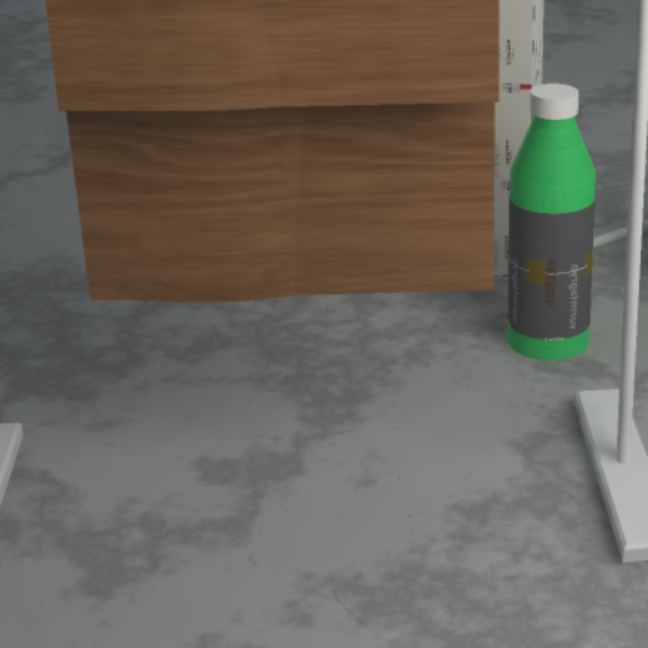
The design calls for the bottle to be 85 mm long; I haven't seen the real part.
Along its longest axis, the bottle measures 179 mm.
